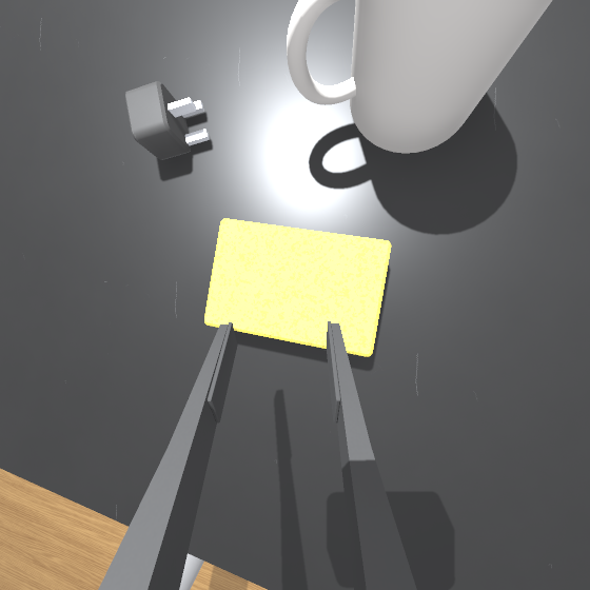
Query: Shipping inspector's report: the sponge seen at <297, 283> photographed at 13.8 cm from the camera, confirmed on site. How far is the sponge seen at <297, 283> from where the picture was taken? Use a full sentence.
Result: In camera coordinates, the sponge seen at <297, 283> has a depth of 13.8 cm.
